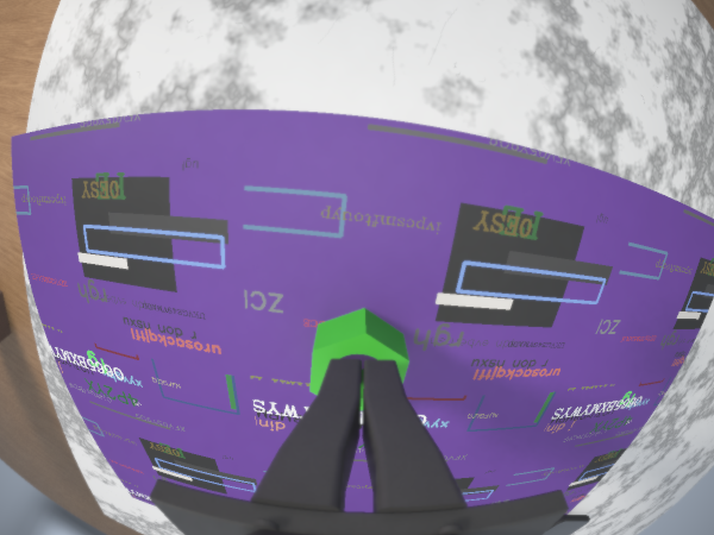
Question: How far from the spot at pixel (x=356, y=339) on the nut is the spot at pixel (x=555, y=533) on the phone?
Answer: 32.6 centimetres

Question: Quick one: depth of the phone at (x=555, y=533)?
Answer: 20.6 centimetres

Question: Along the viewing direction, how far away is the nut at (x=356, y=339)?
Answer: 10.2 centimetres

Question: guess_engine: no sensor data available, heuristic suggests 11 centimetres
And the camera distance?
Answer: 10.2 centimetres

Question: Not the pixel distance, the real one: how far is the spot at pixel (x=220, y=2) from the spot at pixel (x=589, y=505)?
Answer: 44.2 centimetres

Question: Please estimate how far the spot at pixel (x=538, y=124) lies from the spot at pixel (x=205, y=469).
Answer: 24.2 centimetres

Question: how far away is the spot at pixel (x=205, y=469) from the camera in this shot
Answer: 16.1 centimetres

